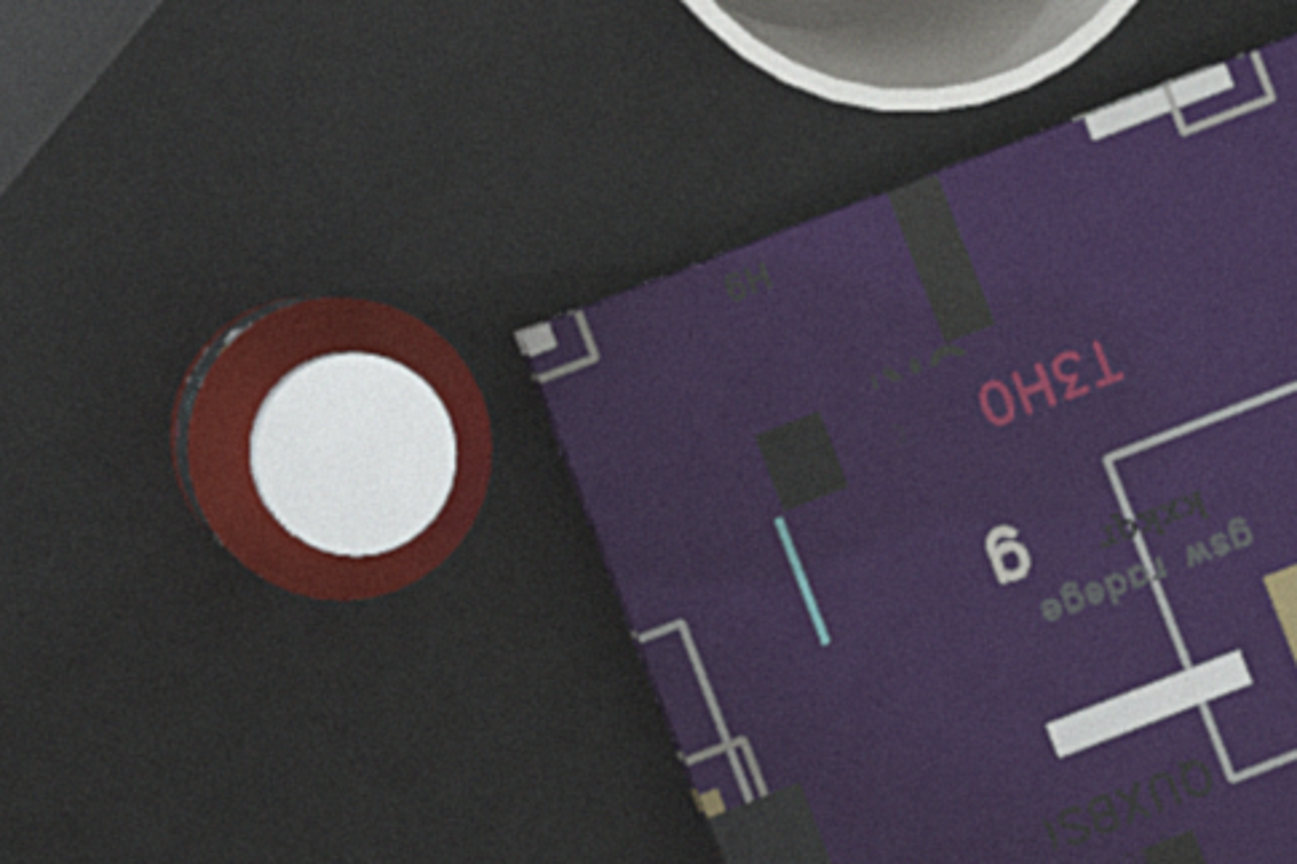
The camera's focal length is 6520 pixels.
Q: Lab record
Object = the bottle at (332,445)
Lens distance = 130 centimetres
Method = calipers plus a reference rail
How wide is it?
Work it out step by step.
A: Distance from the camera: about 130.0 cm (from the question)
Edges: (172, 448), (490, 448)
Size in pixels = 490 - 172 = 318 px
True size = distance from the camera * size in pixels / focal length = 130.0 * 318 / 6520 = 6.3 cm
